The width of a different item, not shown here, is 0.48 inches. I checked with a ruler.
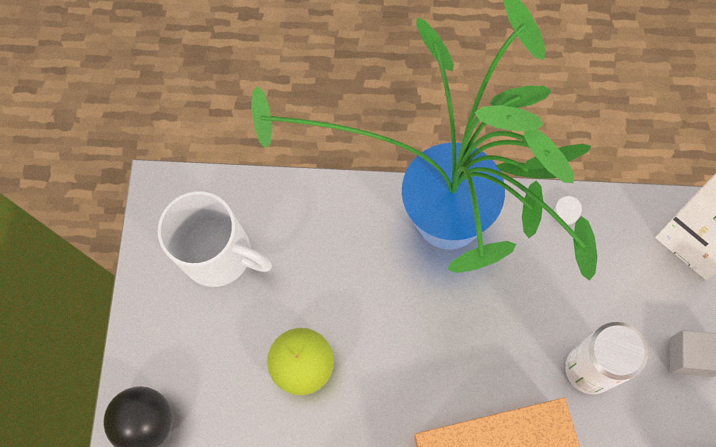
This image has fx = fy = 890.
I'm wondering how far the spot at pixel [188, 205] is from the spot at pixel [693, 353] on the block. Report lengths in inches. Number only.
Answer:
21
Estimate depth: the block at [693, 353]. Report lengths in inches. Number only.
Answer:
34.7
